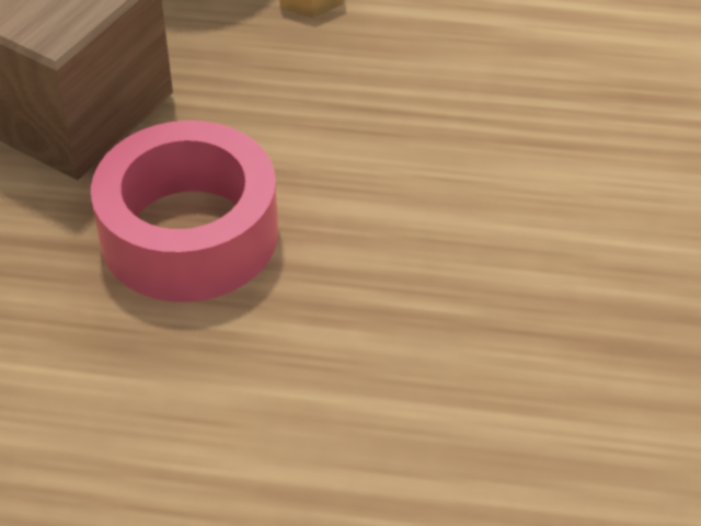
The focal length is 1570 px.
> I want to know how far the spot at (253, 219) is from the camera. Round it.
Around 39 centimetres
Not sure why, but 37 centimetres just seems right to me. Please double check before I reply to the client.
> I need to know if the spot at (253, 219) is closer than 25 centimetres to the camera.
No
